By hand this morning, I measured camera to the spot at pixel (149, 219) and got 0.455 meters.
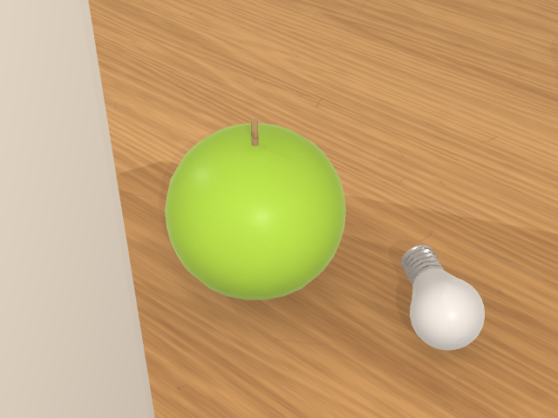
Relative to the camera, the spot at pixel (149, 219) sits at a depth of 0.455 meters.
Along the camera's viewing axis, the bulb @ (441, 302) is 0.364 meters out.
